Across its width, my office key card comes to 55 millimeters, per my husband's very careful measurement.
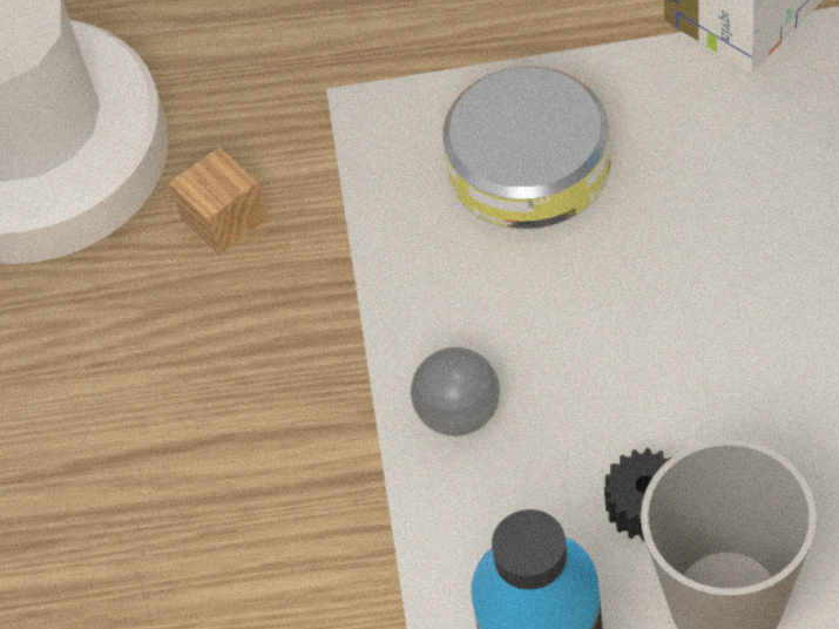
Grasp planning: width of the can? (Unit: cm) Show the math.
Depth ≈ 115.2 cm
Endpoints: (444, 153), (609, 142)
Size in the image = √((609 - 444)² + (153 - 142)²) = 165 px
Focal length ≈ 2270 px
True size = depth · size in the image / focal length = 115.2 · 165 / 2270 = 8.4 cm
